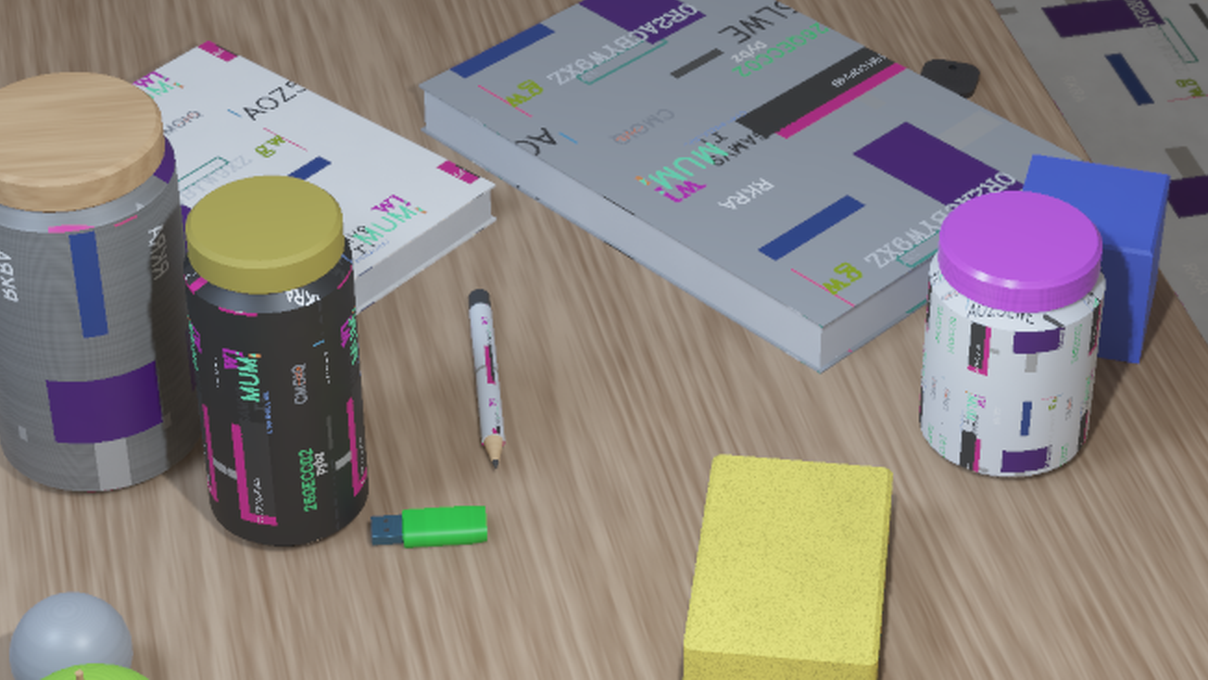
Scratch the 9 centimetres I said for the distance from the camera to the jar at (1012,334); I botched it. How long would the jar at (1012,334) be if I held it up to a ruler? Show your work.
Distance from the camera ~ 114.1 cm
Edges: (999, 477), (1025, 191)
Size in the image = sqrt((1025 - 999)**2 + (477 - 191)**2) = 287 px
Focal length ~ 2940 px
True size = distance from the camera * size in the image / focal length = 114.1 * 287 / 2940 = 11.1 cm
